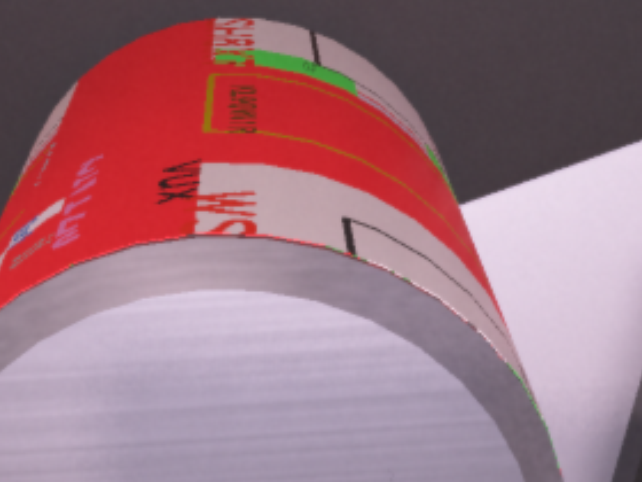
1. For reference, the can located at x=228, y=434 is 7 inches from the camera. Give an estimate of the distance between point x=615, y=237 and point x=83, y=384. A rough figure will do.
It comes to 7 inches.
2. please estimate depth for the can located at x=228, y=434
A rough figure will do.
The answer is 7 inches.
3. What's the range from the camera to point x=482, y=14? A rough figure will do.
The camera is 12 inches from point x=482, y=14.
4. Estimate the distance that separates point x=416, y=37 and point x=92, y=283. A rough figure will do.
5 inches
